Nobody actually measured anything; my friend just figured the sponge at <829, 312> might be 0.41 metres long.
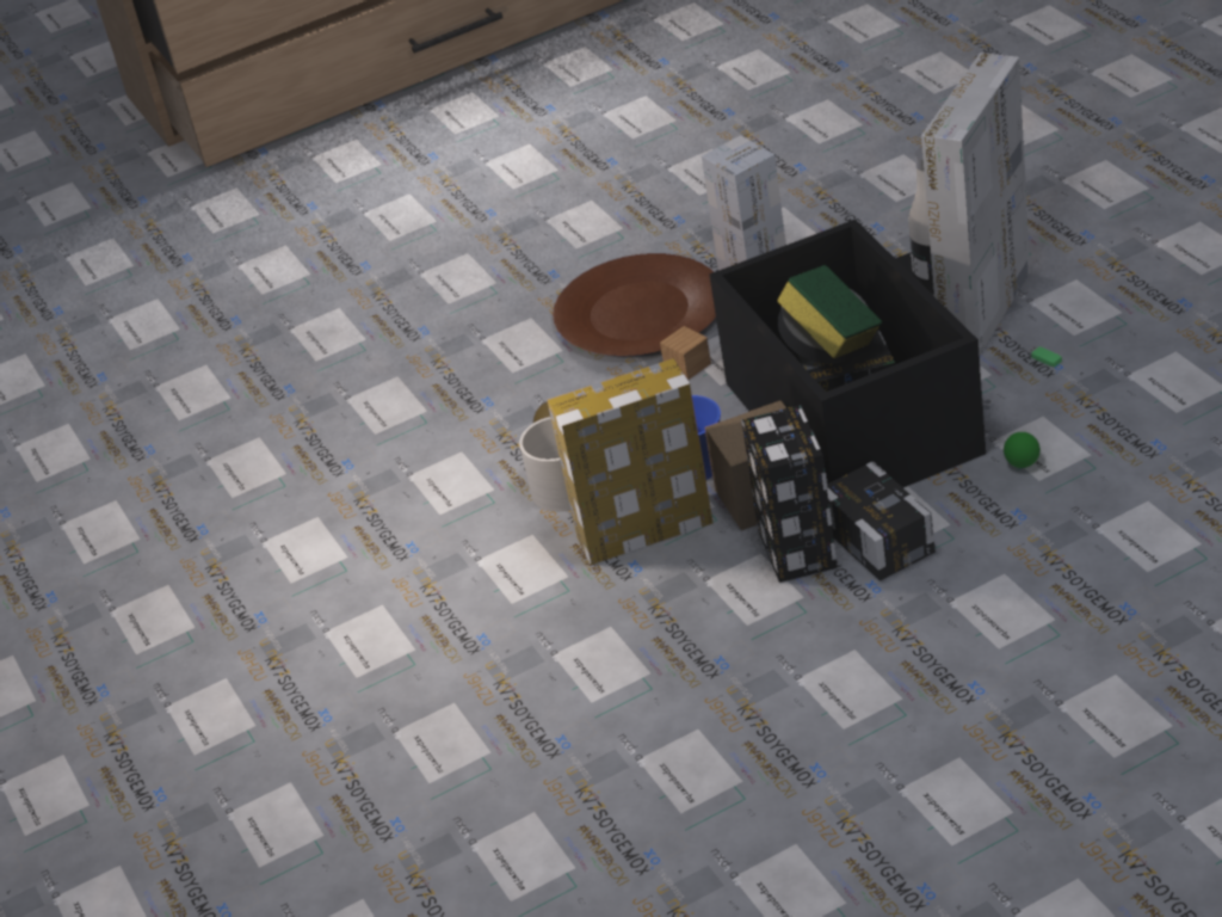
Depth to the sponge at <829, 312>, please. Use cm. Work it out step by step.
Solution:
True span ≈ 11.4 cm
Endpoints: (795, 277), (863, 345)
Span in the image = √((863 − 795)² + (345 − 277)²) = 96 px
Focal length ≈ 2370 px
Depth = focal length × true span ÷ span in the image = 2370 × 11.4 ÷ 96 = 281.4 cm
